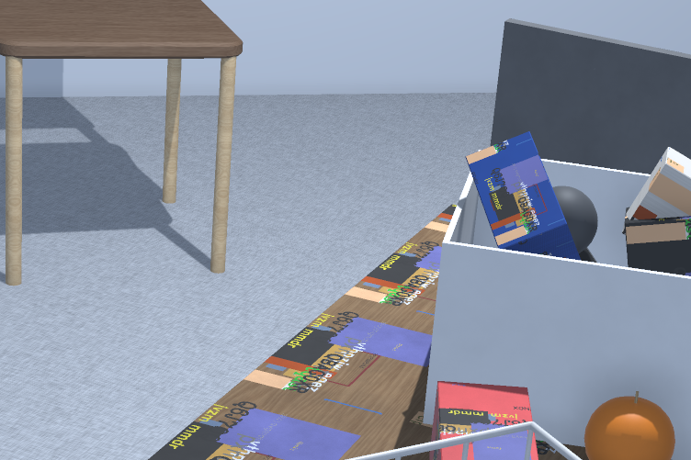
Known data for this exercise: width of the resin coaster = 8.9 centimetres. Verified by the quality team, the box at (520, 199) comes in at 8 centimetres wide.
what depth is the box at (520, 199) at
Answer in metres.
1.89
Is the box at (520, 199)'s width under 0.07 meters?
no
